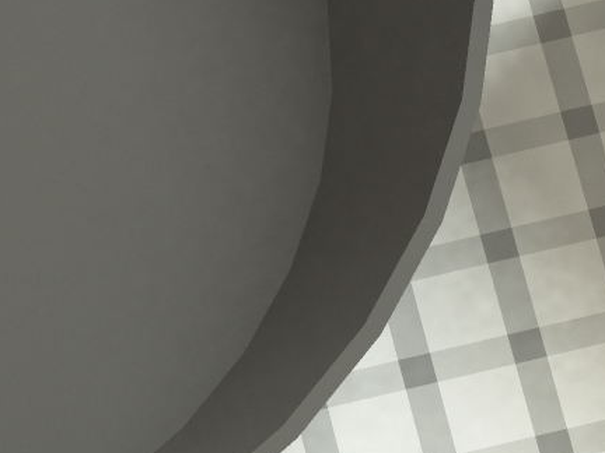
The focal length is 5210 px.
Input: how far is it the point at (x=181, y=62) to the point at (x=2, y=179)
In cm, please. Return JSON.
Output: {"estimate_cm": 3.6}
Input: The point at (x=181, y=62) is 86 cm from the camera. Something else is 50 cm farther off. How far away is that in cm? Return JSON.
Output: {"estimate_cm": 136}
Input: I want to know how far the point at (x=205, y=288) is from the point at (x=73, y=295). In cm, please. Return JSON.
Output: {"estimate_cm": 2.1}
